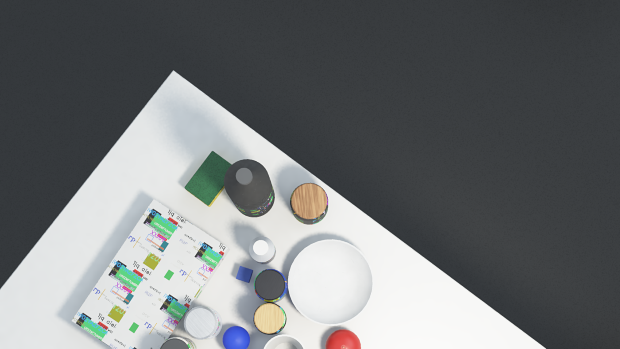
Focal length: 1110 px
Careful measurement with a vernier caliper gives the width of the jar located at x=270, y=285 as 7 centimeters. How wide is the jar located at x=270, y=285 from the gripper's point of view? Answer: 7 centimeters.
